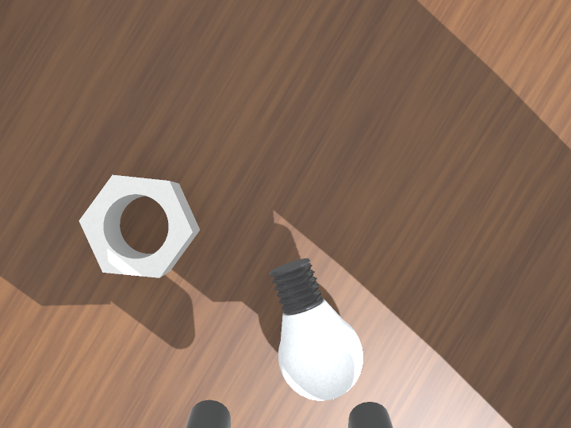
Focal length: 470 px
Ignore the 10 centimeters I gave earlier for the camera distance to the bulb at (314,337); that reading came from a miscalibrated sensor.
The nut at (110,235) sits 13 centimeters from the camera.
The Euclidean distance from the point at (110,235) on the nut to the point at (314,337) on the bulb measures 6 centimeters.
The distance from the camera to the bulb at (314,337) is 12 centimeters.
